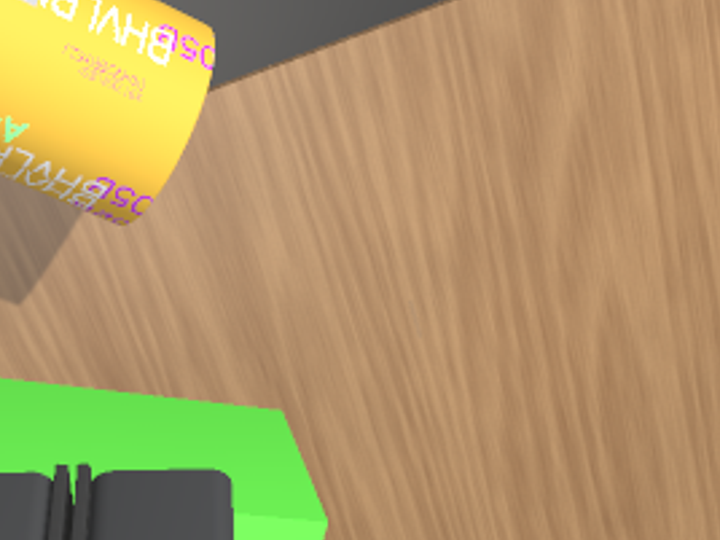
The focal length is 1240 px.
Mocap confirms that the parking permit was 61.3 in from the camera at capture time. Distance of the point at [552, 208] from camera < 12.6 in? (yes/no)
yes

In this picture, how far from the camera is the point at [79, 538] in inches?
Along the camera's viewing axis, the point at [79, 538] is 3.4 in out.

